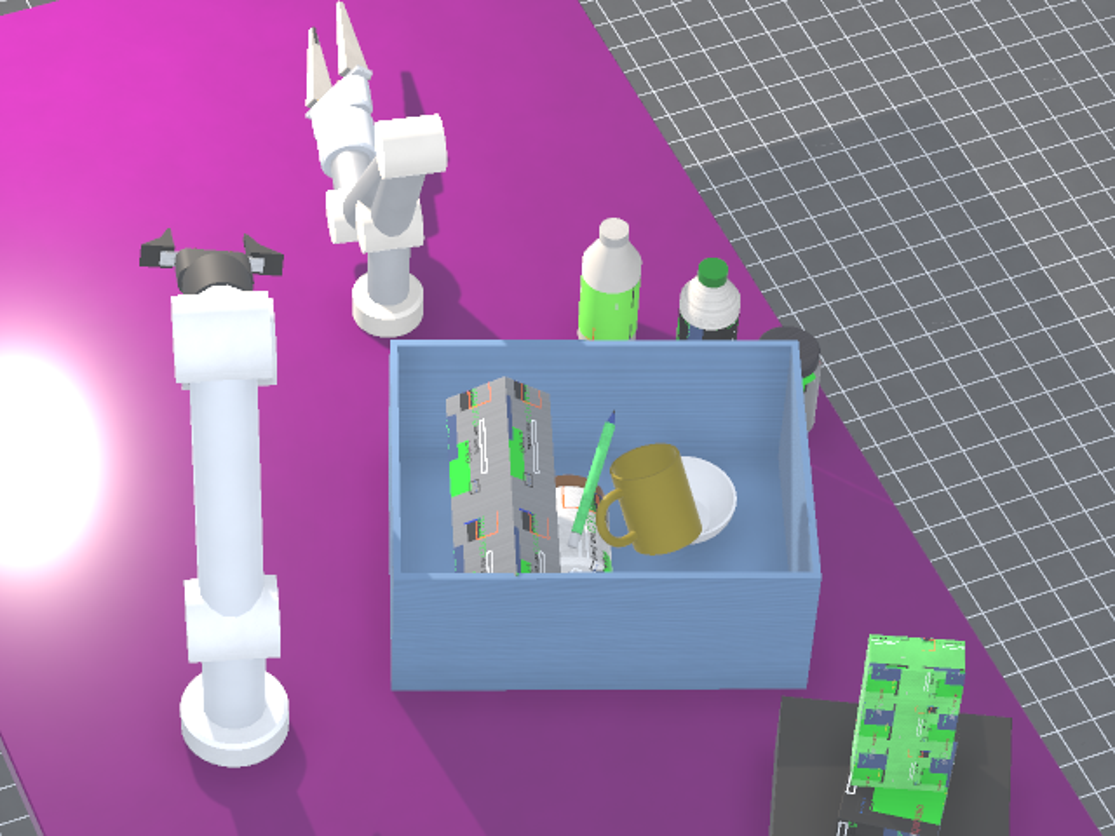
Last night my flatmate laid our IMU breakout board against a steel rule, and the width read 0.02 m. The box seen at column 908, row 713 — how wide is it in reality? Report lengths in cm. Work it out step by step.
Distance from the camera ~ 386.6 cm
Opposite edges: (860, 706), (955, 720)
Apparent size = sqrt((955 - 860)**2 + (720 - 706)**2) = 96 px
Focal length ~ 4330 px
Physical size = distance from the camera * apparent size / focal length = 386.6 * 96 / 4330 = 8.6 cm
